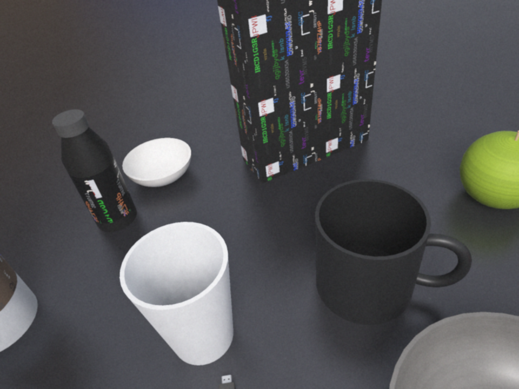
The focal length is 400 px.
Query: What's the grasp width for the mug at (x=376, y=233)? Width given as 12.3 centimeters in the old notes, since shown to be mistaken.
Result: Approximately 11 centimeters
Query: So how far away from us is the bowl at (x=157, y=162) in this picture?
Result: Approximately 54.6 centimeters
